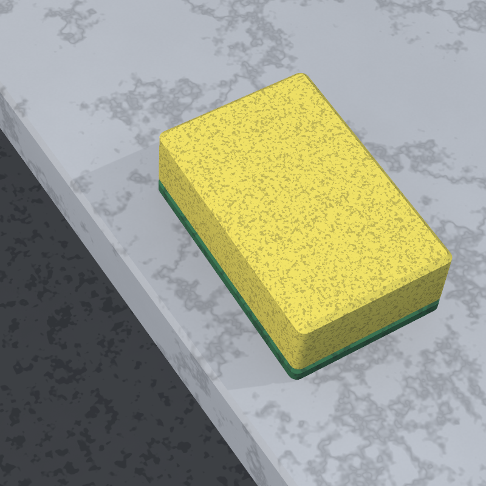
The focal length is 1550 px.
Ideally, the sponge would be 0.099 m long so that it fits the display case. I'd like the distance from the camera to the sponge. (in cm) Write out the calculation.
True size ≈ 9.8 cm
Opposite edges: (223, 105), (384, 335)
Size in the image = √((384 − 223)² + (335 − 105)²) = 281 px
Distance = focal length × true size ÷ size in the image = 1550 × 9.8 ÷ 281 = 54.1 cm
